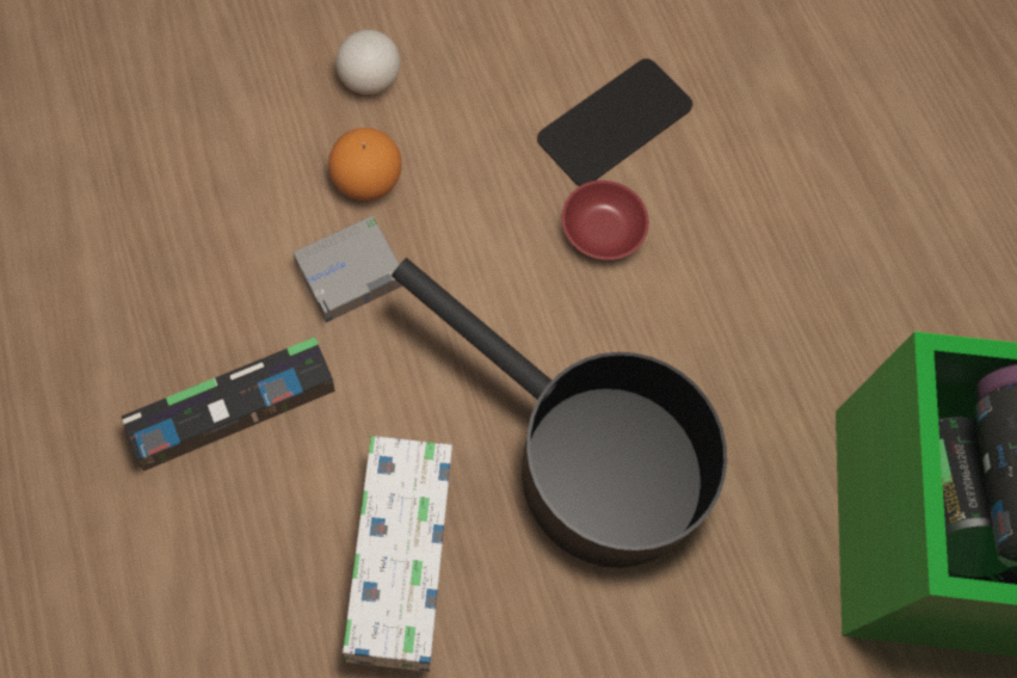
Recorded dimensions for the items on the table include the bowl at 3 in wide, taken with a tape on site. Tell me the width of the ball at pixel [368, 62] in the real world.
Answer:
Around 2.3 in
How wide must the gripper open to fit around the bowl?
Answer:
3 in
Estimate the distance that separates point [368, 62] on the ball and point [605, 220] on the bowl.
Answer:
Around 10.1 in
